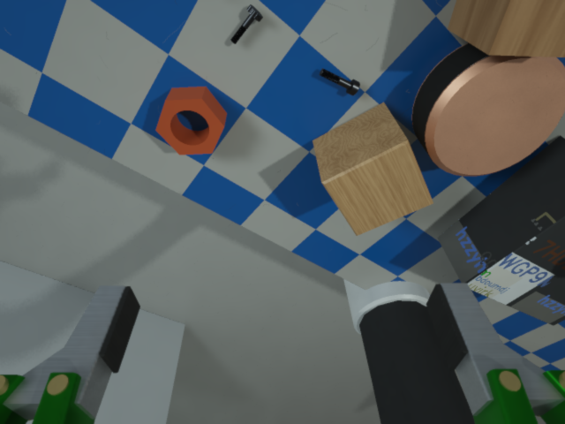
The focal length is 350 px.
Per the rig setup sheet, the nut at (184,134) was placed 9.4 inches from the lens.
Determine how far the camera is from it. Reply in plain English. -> 9.4 inches.
